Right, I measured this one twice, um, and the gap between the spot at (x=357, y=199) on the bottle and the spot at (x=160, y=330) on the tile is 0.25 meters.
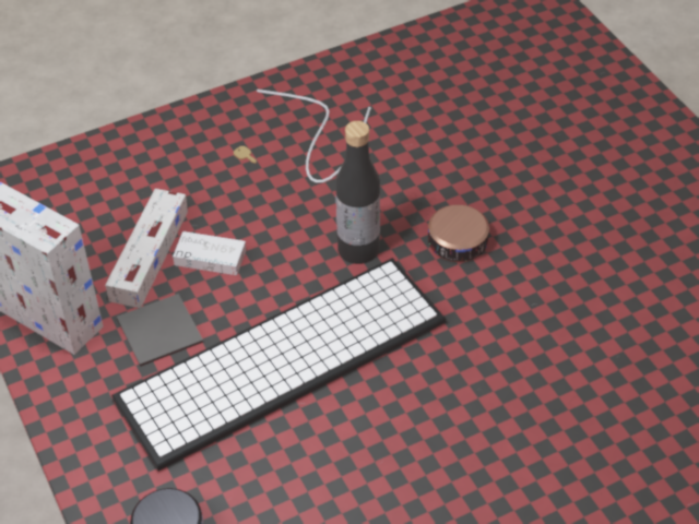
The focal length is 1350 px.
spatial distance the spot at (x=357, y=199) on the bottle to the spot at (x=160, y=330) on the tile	0.25 meters
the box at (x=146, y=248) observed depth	1.47 meters
